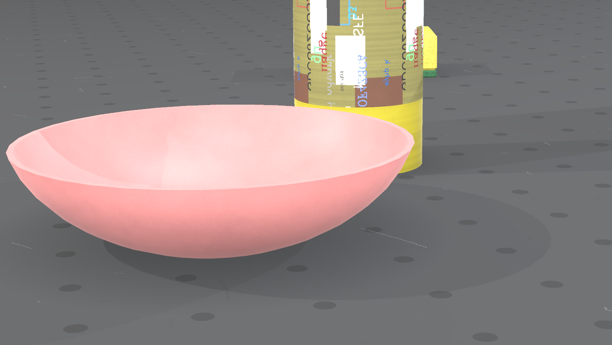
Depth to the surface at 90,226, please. The surface at 90,226 sits about 20 inches away.
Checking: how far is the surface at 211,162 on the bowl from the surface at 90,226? My estimate is 5.5 inches.
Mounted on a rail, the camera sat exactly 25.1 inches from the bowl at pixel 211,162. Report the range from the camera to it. 25.1 inches, going by the figure you gave.
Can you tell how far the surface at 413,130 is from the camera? Depth: 27 inches.
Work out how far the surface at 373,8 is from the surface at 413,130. Straight line: 3 inches.
